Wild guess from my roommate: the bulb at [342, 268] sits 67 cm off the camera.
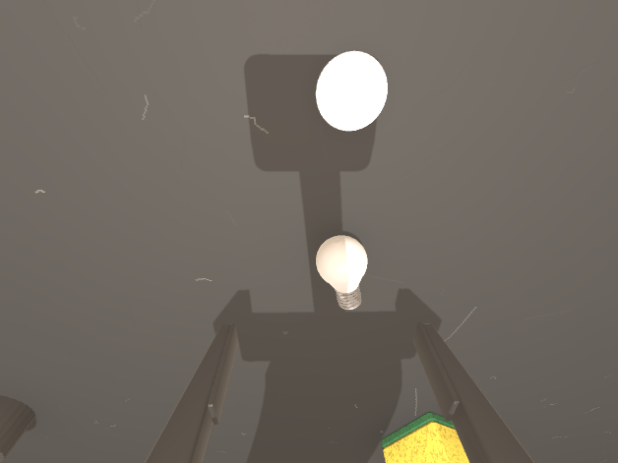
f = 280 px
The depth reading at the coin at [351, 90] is 9.7 cm.
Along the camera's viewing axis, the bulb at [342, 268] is 11.3 cm out.
